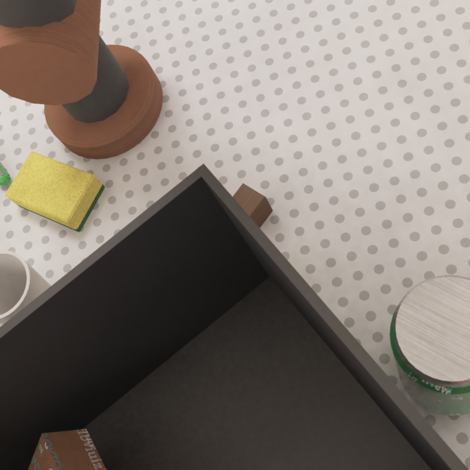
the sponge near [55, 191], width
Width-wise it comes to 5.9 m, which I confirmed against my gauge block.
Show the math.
5.9 m can't be right, so I'll go by the picture.
Distance: about 75.5 cm
Edges: (44, 216), (66, 164)
Span in pixels = sqrt((66 - 44)^2 + (216 - 164)^2) = 56 px
Focal length: about 730 px
Actual span = distance * span in pixels / focal length = 75.5 * 56 / 730 = 5.8 cm
